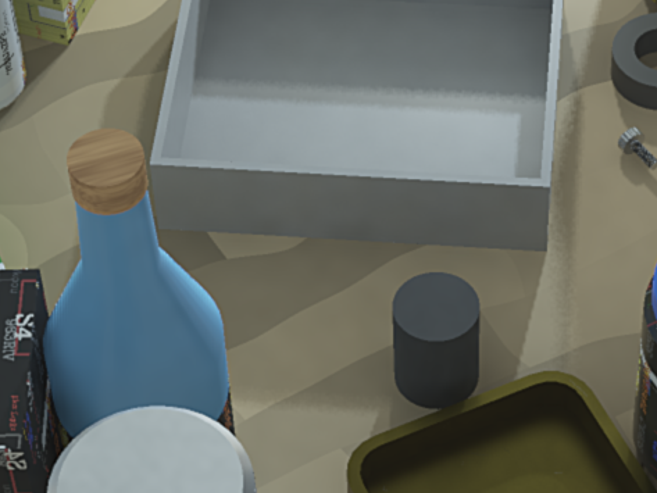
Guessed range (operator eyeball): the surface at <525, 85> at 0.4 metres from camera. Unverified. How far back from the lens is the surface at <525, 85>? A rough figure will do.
I'd say 1.4 metres.

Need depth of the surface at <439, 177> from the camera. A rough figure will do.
About 1.3 metres from the camera.

